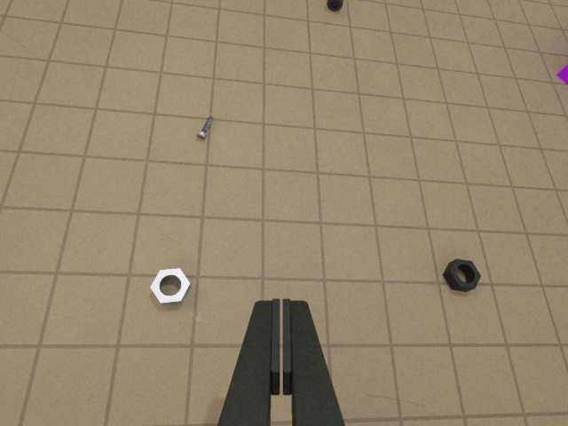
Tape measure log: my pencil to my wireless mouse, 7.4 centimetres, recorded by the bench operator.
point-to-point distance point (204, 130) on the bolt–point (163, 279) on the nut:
9.3 centimetres
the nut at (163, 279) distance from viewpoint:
18.5 centimetres
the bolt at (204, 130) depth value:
22.7 centimetres
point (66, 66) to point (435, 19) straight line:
28.3 centimetres
